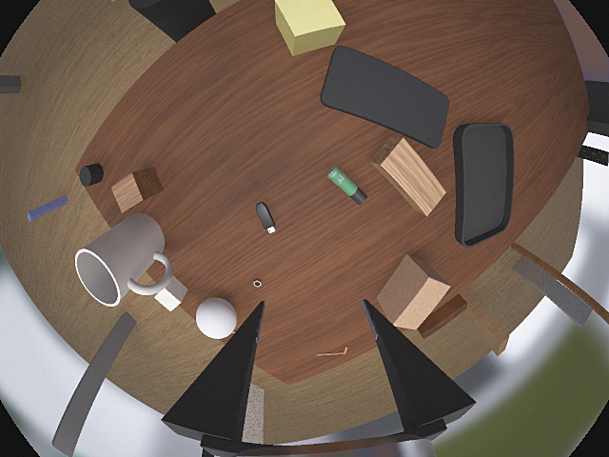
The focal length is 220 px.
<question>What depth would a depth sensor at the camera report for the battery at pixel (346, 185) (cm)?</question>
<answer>22.3</answer>
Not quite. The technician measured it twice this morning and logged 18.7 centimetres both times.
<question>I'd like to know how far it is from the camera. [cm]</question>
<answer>18.7</answer>
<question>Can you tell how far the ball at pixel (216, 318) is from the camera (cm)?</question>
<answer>19.7</answer>
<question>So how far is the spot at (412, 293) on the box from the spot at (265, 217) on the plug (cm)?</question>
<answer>16.7</answer>
